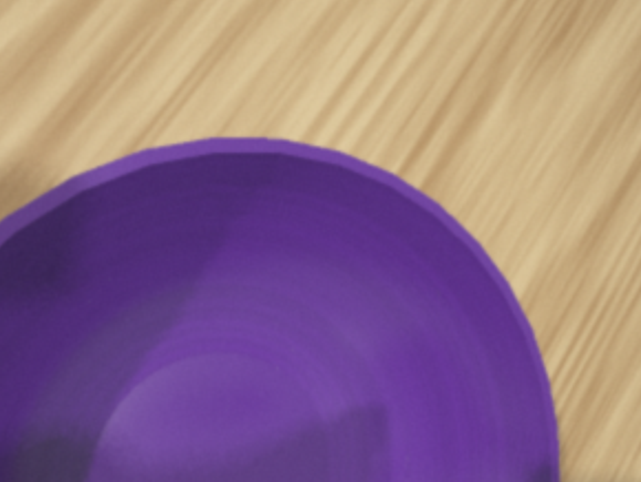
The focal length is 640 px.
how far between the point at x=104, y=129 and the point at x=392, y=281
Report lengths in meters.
Going straight from the point at x=104, y=129 to the point at x=392, y=281 covers 0.084 m.
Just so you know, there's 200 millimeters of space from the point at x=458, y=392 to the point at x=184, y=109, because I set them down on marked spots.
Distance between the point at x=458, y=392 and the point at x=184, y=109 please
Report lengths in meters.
As the crow flies, the point at x=458, y=392 to the point at x=184, y=109 is 0.2 m.
